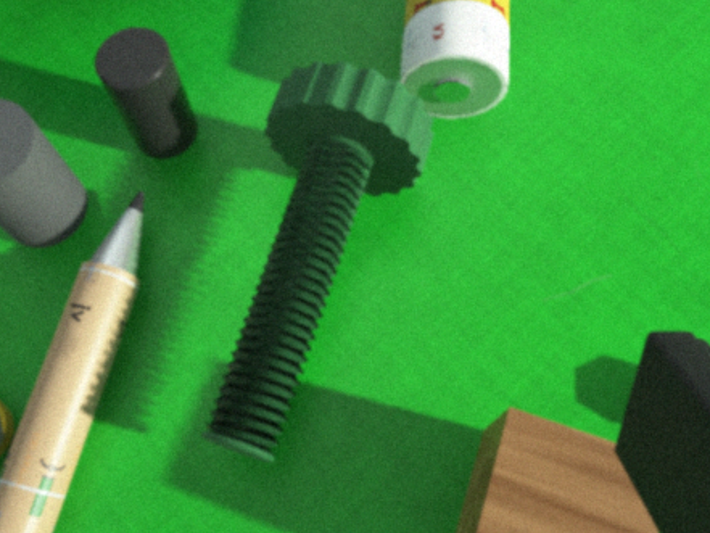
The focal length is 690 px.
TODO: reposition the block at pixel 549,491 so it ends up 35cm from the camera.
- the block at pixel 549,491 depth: 16cm.
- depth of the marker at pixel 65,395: 18cm.
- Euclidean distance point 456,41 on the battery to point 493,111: 4cm.
